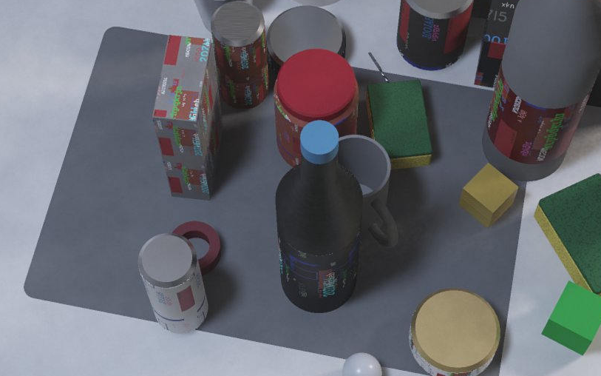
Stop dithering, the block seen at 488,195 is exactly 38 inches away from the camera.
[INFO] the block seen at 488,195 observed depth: 38 inches
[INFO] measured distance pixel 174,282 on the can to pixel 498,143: 11.3 inches
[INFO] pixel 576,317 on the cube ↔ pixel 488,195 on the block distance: 4.6 inches
